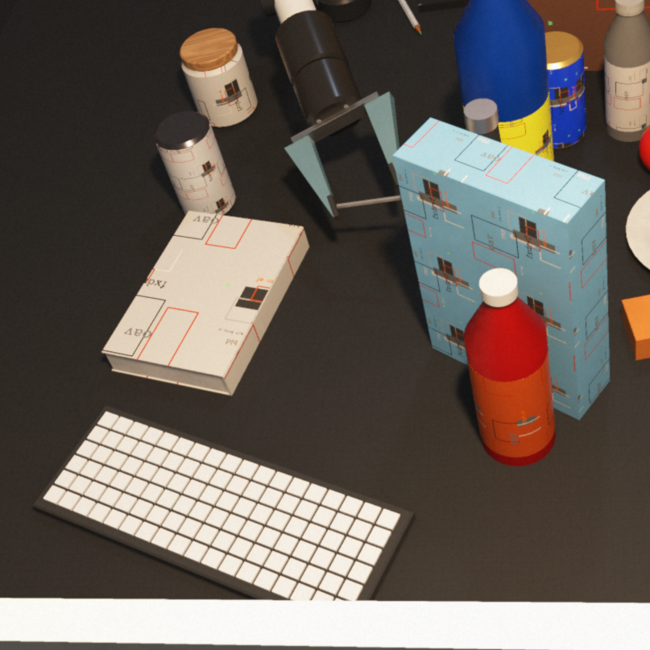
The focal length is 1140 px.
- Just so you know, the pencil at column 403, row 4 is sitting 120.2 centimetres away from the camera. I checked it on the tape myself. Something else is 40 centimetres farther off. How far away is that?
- Going by the figure you gave, it's 160.2 centimetres.
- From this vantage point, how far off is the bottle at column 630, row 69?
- The depth is 94.8 centimetres.
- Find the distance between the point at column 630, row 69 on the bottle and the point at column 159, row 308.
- 44 centimetres
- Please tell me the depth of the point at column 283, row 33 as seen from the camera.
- 98.1 centimetres.
